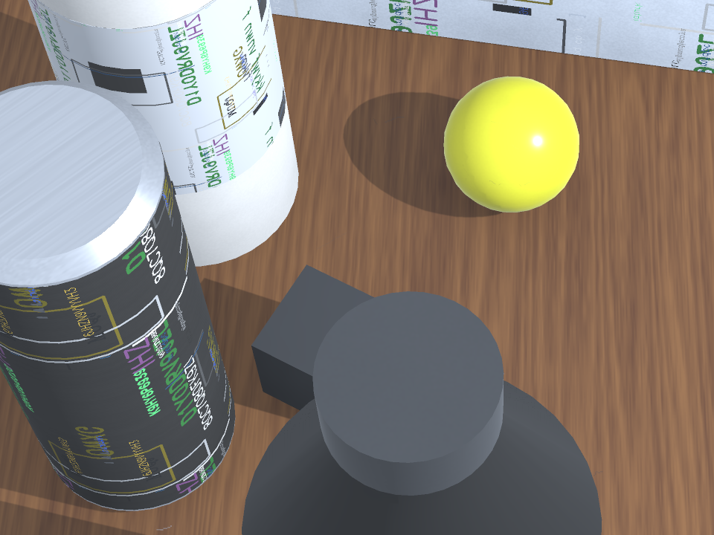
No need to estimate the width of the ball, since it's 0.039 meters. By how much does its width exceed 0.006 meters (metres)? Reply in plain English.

That would be 0.033 meters.

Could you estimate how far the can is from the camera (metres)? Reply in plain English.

It's 0.397 meters away.

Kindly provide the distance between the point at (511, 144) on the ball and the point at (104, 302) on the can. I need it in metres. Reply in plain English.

It comes to 0.153 meters.

